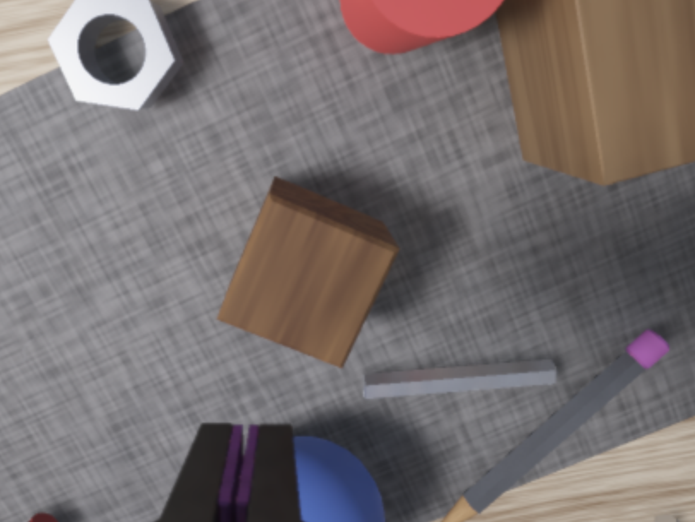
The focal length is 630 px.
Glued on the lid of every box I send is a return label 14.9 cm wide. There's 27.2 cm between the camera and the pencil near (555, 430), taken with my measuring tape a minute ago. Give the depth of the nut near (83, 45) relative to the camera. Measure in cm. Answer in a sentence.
Along the camera's viewing axis, the nut near (83, 45) is 21.5 cm out.

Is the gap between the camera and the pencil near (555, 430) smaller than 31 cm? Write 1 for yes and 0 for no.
1

